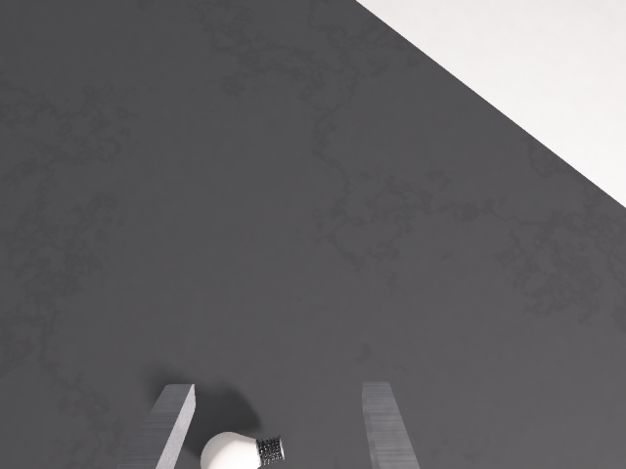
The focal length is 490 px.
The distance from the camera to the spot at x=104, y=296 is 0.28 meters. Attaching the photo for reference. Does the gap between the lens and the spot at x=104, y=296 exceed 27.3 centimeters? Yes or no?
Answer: yes
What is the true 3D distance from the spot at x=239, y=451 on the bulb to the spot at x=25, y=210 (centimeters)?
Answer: It comes to 19.7 centimeters.
